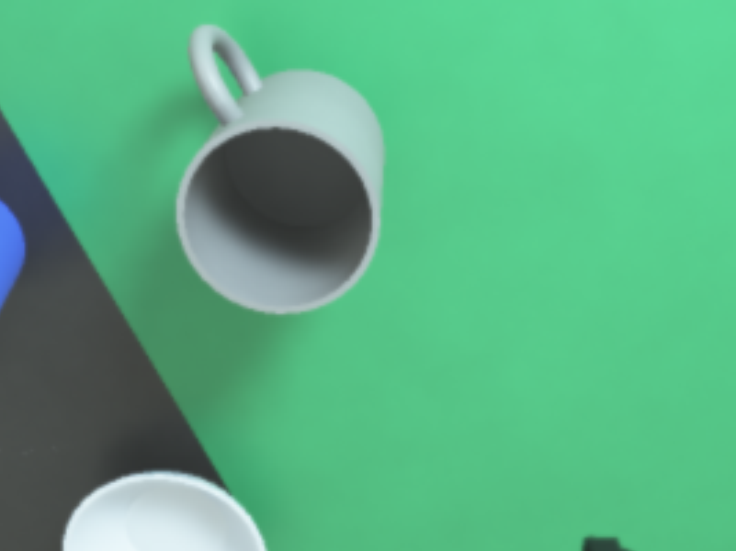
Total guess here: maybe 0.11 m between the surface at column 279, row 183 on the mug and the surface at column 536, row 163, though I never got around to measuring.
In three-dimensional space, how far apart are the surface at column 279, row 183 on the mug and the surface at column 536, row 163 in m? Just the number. 0.13
